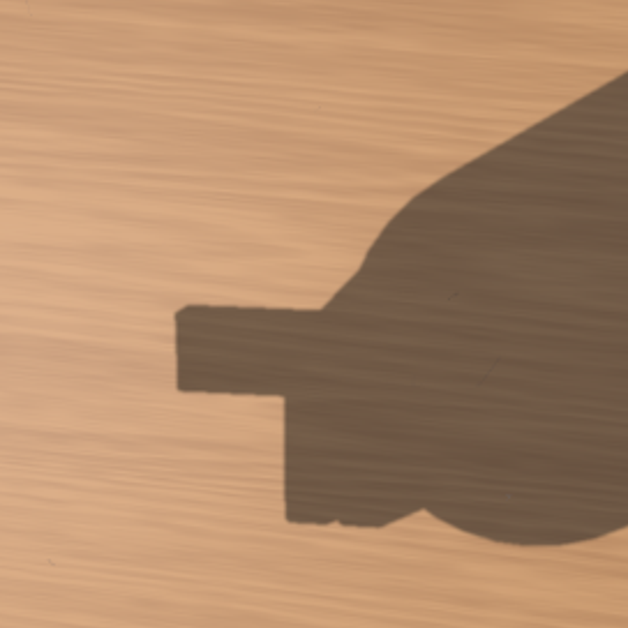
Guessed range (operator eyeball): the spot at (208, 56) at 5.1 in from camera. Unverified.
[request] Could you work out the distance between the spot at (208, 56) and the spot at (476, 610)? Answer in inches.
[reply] approx. 4.4 in
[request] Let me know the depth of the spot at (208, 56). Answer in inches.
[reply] approx. 5.7 in
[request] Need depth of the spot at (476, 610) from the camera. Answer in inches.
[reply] approx. 6.5 in
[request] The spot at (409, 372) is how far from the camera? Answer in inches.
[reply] approx. 6.2 in
